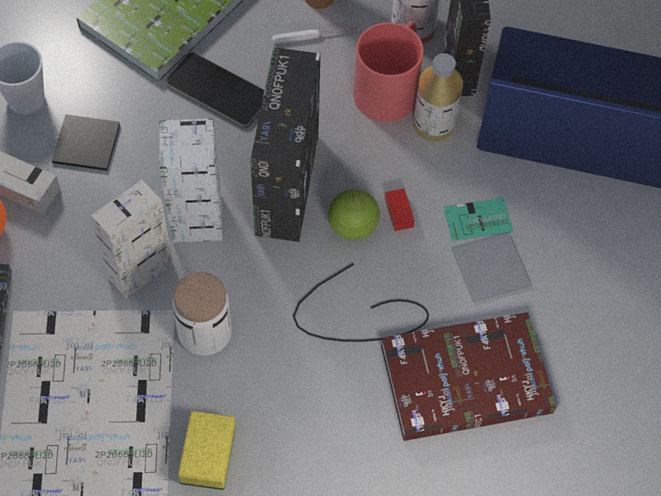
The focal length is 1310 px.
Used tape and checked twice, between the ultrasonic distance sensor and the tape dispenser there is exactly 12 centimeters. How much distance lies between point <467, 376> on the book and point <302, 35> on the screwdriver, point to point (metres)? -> About 0.58 m, straight-line.
